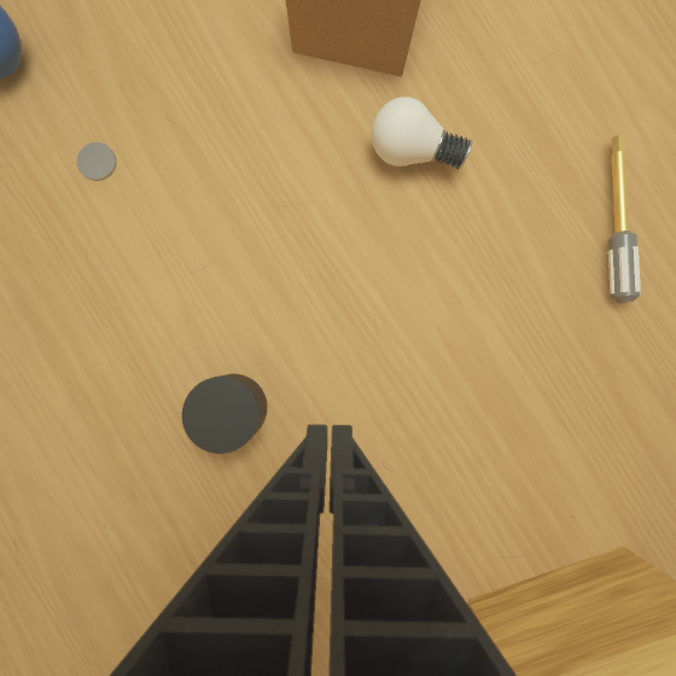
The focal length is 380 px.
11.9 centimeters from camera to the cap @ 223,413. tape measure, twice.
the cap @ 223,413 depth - 11.9 centimeters
